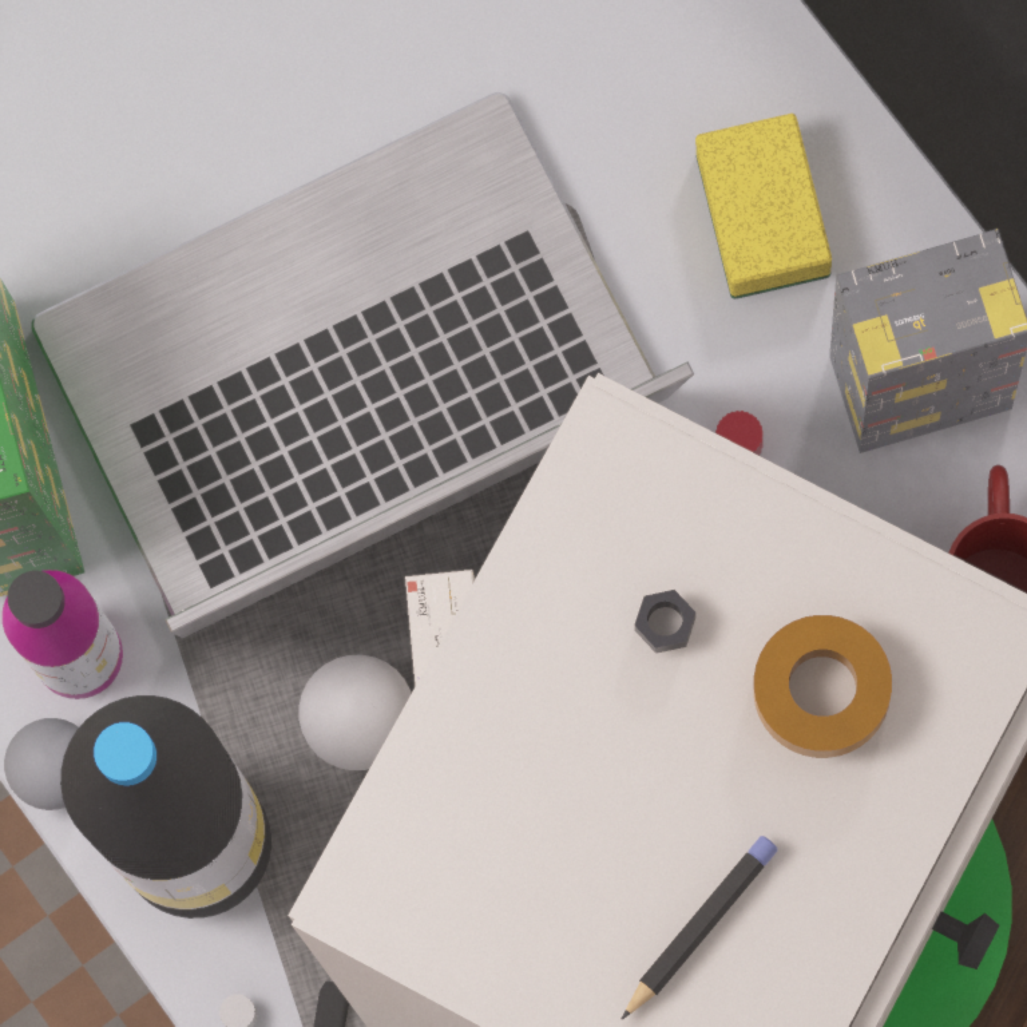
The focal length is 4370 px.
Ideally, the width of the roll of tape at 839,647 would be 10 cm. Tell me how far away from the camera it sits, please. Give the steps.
Physical span ≈ 6.4 cm
Endpoints: (753, 686), (891, 686)
Apparent span = 891 − 753 = 138 px
Distance = focal length × physical span / apparent span = 4370 × 6.4 / 138 = 202.7 cm
